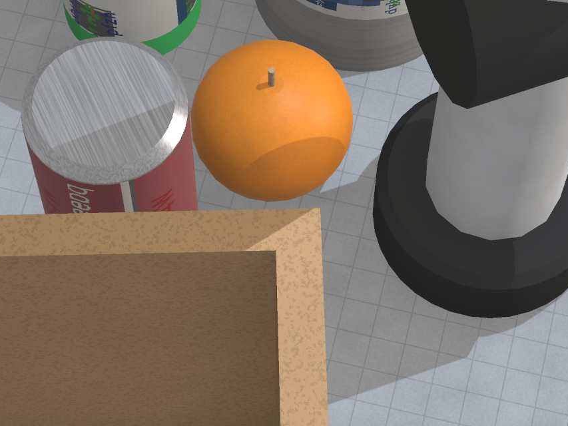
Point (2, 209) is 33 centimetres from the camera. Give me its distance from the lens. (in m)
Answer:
0.33 meters
